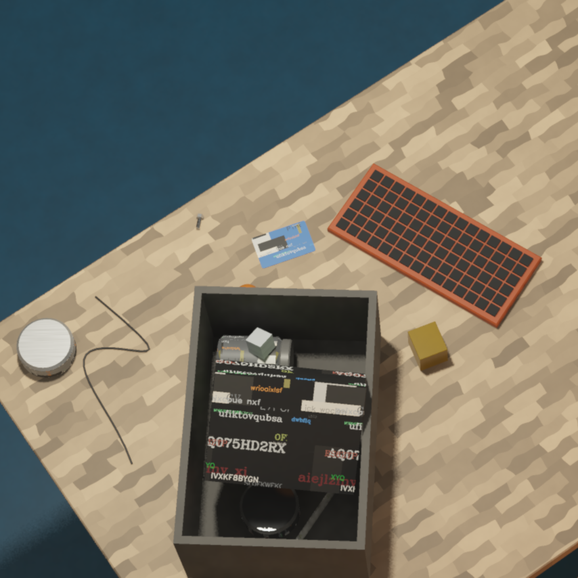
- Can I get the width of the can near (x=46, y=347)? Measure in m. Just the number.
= 0.08
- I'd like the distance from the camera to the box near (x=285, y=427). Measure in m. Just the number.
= 2.99
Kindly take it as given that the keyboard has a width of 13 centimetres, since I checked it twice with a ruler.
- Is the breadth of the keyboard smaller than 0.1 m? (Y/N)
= N.
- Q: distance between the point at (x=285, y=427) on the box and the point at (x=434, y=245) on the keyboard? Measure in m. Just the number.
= 0.44
